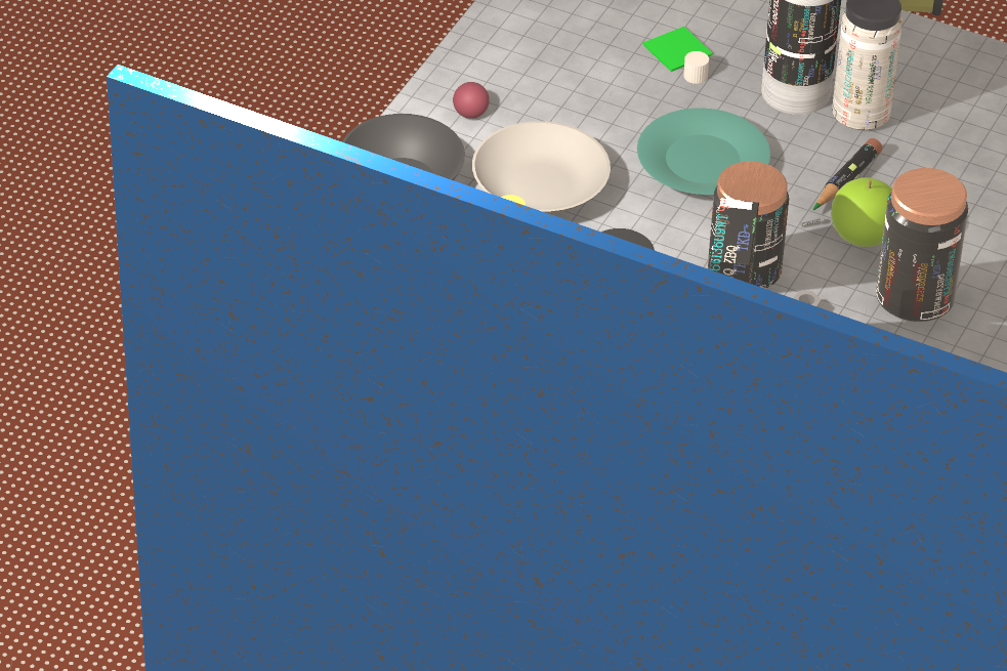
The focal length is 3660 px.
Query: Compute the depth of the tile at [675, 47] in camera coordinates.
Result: 4.08 metres
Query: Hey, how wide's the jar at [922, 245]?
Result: 0.08 metres
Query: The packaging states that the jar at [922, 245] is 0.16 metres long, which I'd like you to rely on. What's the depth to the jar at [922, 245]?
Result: 3.69 metres
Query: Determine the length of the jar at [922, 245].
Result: 0.16 metres
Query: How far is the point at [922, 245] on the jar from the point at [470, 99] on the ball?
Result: 0.56 metres
